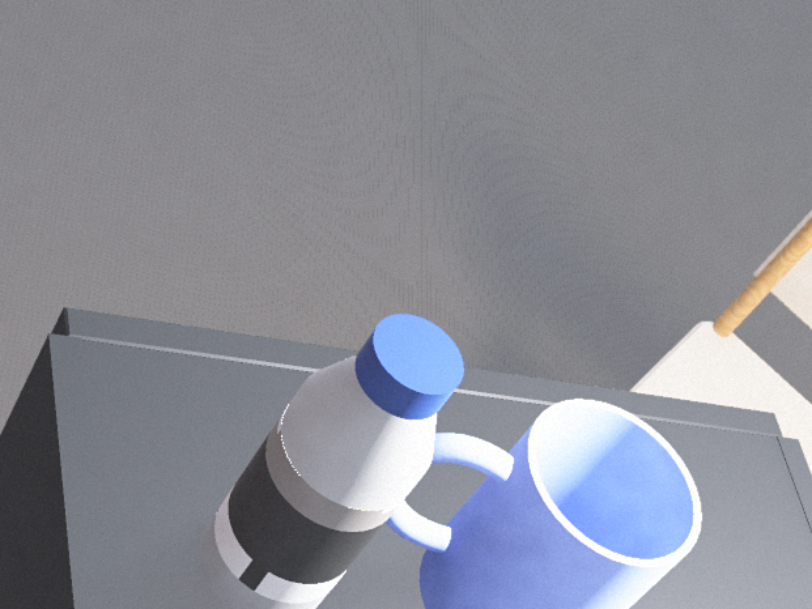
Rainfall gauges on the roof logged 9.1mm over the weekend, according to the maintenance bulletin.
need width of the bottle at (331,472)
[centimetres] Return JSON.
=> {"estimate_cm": 4.6}
